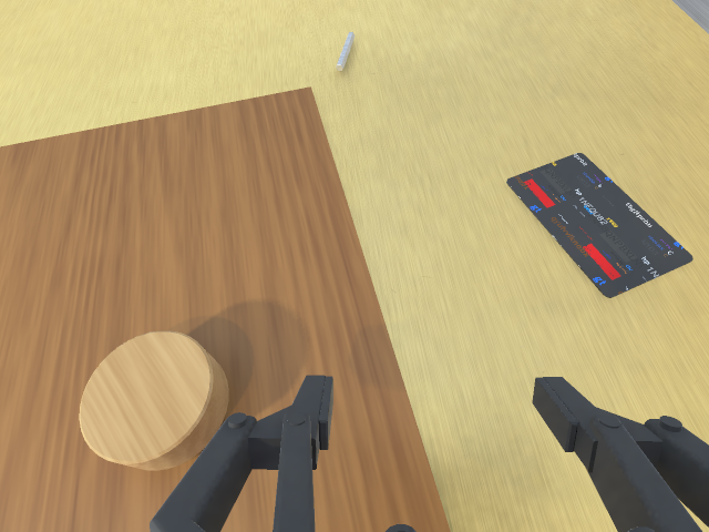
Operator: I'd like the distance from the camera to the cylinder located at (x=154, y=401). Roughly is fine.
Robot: 16cm
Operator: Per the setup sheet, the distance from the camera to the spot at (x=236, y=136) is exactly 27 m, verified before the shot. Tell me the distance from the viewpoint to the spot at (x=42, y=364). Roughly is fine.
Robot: 19cm
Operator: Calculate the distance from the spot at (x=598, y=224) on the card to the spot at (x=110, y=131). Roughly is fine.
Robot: 31cm
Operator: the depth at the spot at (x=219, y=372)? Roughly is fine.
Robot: 17cm
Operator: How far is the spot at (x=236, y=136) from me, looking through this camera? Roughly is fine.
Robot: Roughly 27cm. The 27 m figure must have the wrong number or unit.
